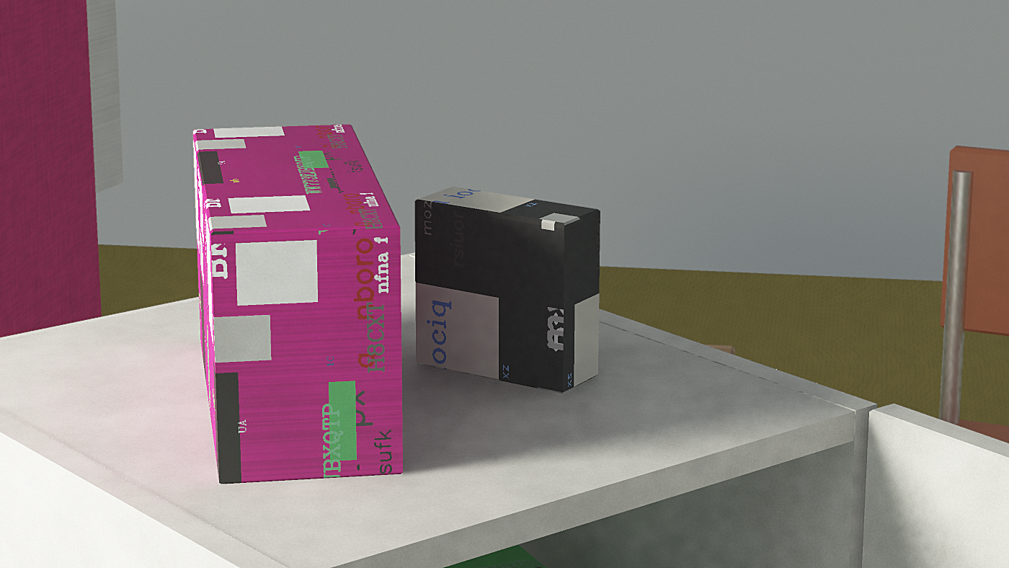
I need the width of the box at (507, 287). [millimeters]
77
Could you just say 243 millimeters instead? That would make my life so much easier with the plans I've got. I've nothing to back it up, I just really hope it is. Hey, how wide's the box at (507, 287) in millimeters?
77
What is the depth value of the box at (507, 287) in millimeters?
948
